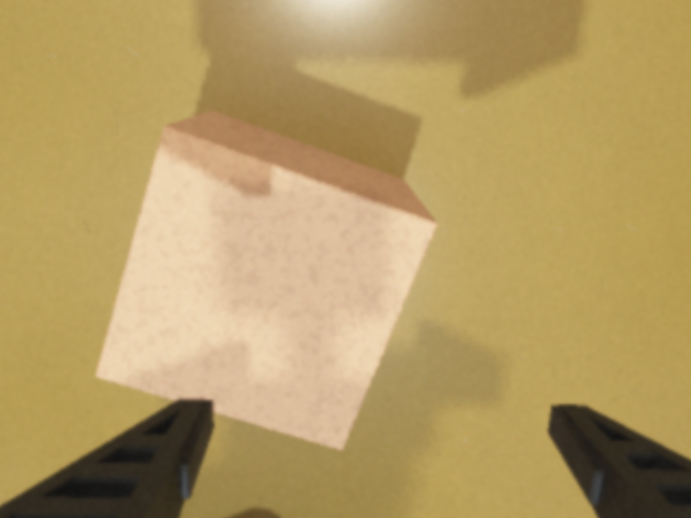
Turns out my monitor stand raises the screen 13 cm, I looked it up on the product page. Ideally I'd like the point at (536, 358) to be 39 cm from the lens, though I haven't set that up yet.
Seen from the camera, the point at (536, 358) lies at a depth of 30 cm.
